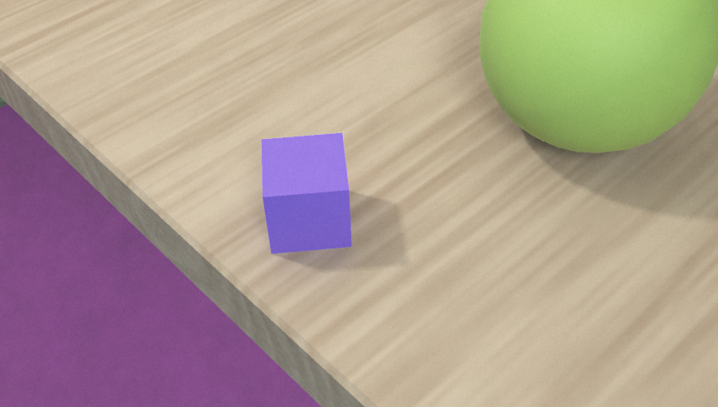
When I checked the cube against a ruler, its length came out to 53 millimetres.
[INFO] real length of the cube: 53 millimetres
